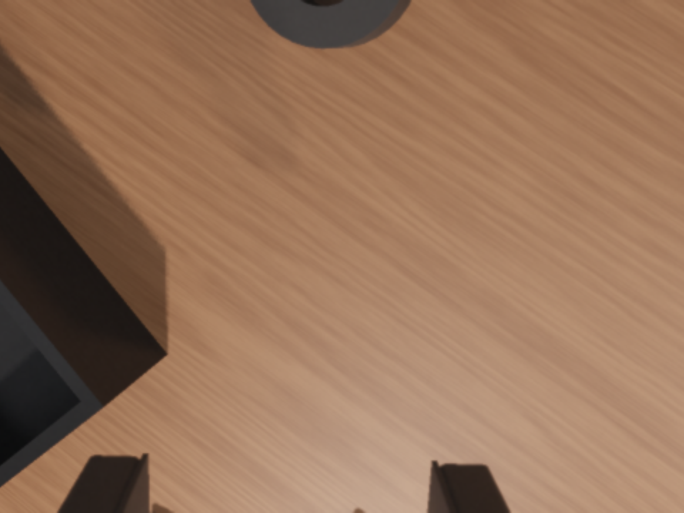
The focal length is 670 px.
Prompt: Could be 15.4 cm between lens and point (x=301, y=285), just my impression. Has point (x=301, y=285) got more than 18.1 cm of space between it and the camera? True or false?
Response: True.

